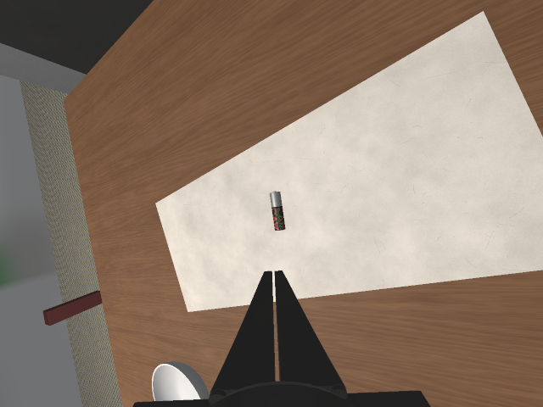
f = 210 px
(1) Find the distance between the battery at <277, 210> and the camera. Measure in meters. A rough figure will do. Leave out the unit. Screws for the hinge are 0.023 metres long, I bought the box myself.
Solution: 0.26
